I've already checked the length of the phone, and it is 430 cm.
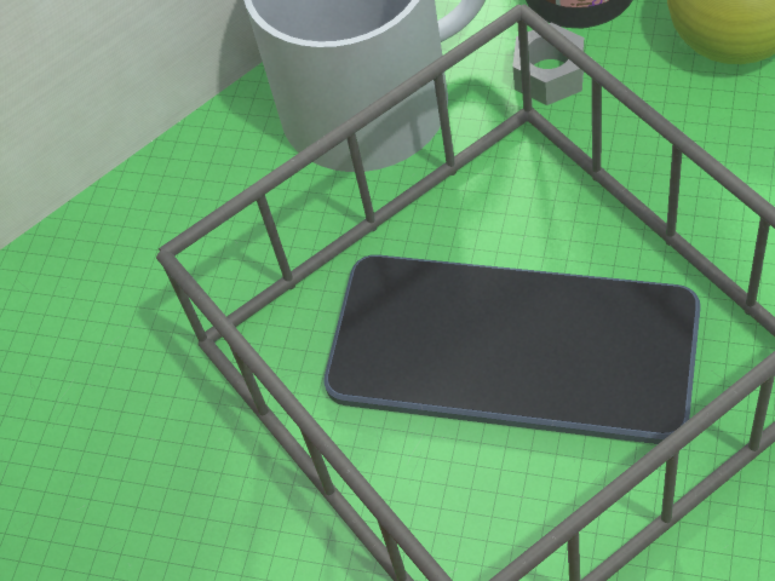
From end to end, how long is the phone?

I think there's been a mix-up: it looks like 15.1 cm, not 430 cm.

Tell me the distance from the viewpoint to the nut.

64.9 cm

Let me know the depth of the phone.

58.6 cm

